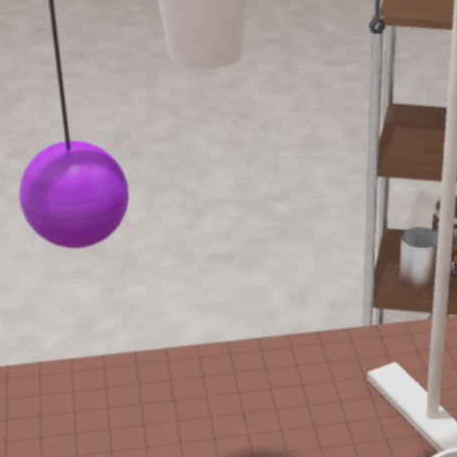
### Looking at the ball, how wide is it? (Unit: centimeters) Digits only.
6.5

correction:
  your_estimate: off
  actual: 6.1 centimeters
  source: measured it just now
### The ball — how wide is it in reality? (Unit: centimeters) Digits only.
6.1

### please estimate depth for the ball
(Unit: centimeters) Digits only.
71.3

